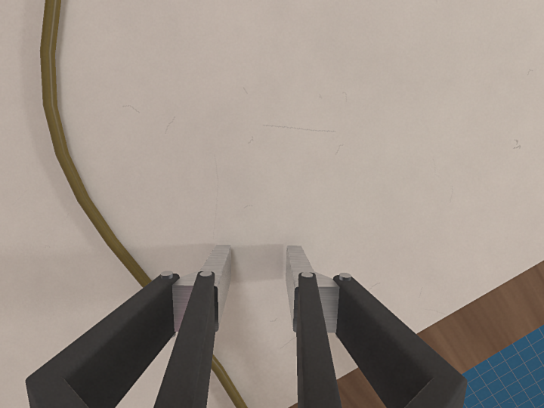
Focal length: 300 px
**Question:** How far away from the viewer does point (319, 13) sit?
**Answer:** 14.2 centimeters

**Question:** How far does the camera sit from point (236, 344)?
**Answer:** 17.6 centimeters

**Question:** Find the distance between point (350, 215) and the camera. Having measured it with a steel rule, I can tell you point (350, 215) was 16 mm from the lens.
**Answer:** About 16.3 centimeters, going by the photo. Is 16 mm a typo?

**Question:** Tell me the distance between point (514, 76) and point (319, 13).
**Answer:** 10.2 centimeters

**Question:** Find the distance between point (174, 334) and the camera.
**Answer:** 12.2 centimeters

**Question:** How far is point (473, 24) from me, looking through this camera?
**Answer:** 14.5 centimeters

